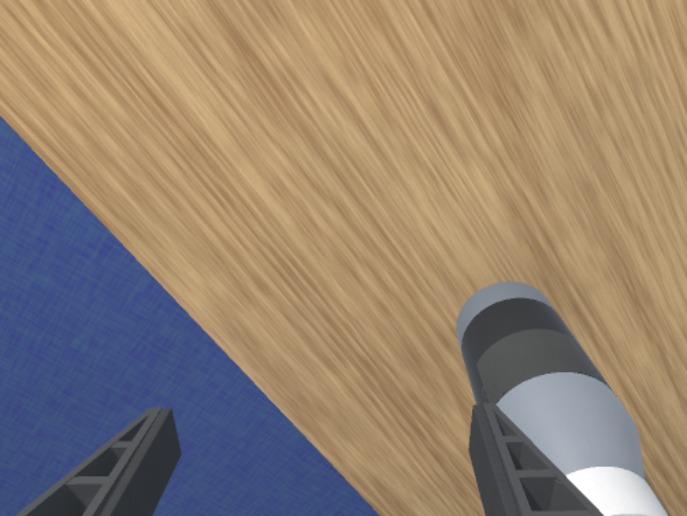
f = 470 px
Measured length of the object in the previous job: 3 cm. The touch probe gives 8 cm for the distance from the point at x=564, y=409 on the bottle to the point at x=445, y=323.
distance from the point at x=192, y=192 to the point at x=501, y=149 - 12 cm.
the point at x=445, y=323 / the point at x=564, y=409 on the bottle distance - 8 cm.
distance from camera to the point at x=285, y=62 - 16 cm.
